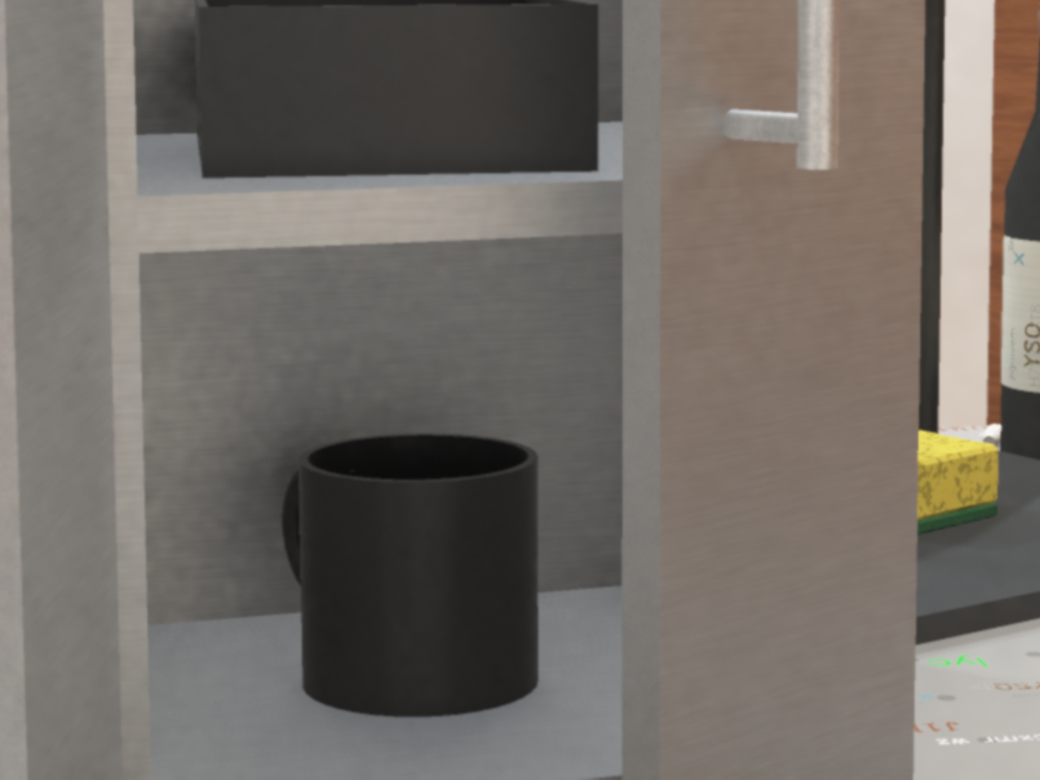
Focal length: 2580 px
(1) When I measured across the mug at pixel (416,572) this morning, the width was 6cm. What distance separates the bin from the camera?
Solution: The depth is 57cm.
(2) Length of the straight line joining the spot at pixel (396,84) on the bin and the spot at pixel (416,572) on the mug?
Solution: It comes to 12cm.
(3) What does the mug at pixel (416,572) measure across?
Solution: 6cm
